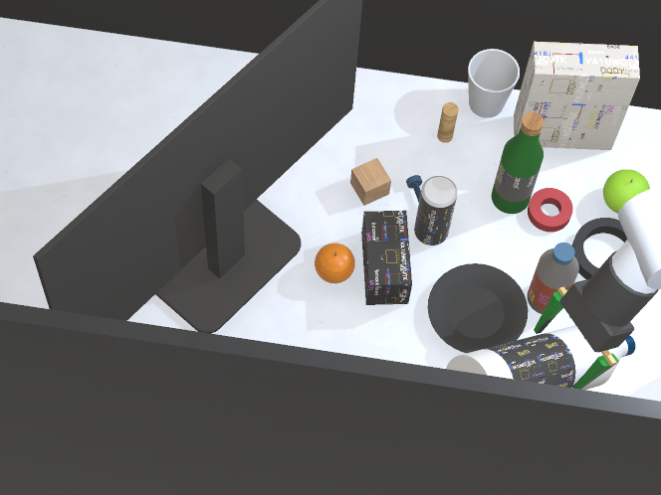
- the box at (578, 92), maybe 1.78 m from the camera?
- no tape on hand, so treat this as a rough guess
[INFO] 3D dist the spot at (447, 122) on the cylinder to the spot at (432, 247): 0.2 m
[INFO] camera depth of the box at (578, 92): 2.33 m
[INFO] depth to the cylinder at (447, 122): 2.41 m
